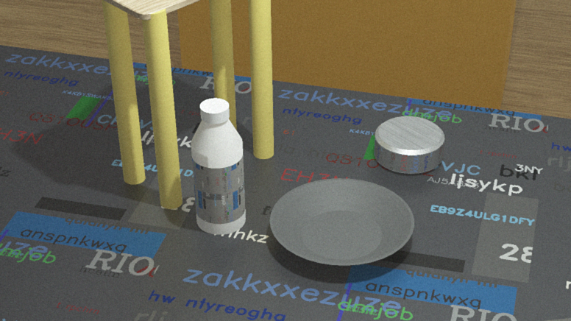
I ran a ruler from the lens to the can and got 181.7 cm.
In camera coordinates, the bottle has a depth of 162 cm.
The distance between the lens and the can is 181.7 cm.
